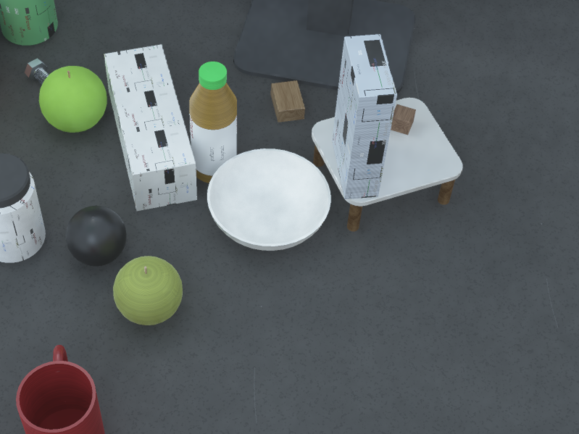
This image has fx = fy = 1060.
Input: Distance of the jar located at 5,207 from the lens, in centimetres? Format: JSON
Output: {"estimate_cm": 109.2}
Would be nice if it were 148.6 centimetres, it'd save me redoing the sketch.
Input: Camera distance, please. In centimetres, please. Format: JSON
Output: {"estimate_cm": 109.2}
